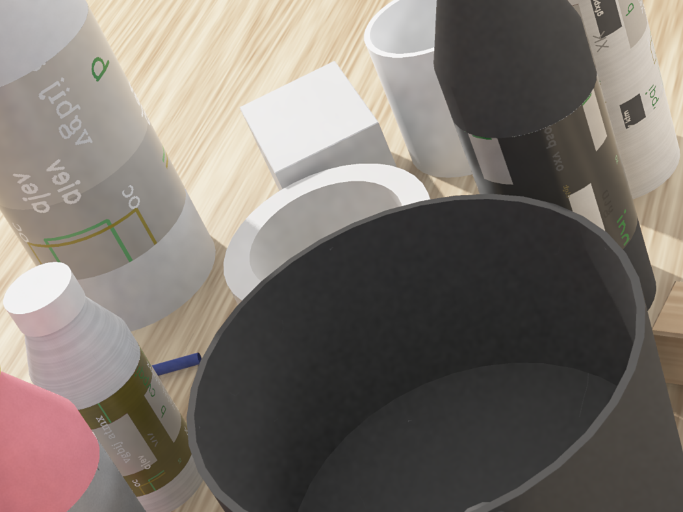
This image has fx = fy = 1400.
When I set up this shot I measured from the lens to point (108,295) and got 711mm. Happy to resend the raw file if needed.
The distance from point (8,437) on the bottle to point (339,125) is 276mm.
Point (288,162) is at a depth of 690mm.
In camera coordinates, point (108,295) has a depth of 711mm.
